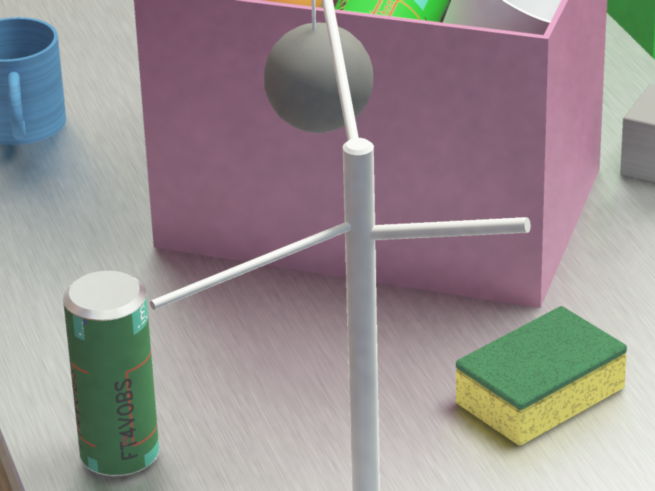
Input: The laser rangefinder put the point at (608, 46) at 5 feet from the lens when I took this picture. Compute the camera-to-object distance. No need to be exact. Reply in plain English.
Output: 5 feet from the camera.
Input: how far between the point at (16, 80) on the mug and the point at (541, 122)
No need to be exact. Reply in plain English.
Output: Straight line: 1 foot.
